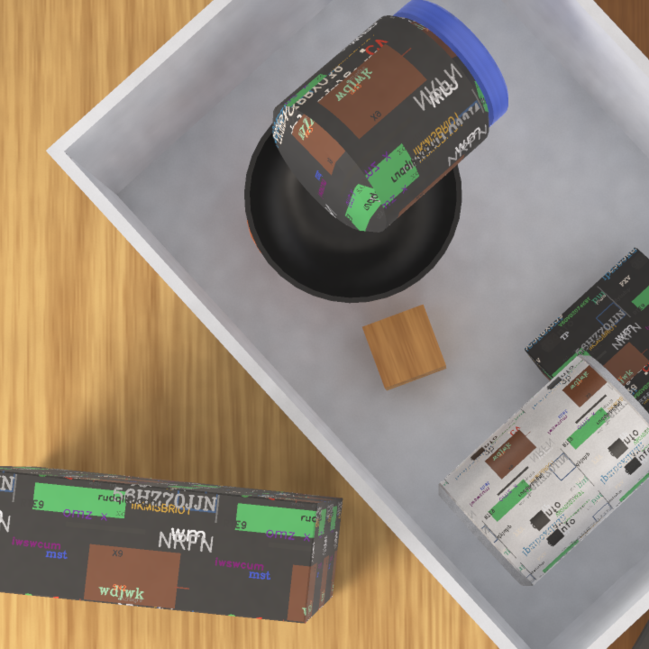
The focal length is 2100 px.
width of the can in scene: 72 mm.
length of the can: 110 mm.
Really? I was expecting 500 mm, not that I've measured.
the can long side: 110 mm.
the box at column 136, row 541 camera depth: 1008 mm.
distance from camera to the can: 1090 mm.
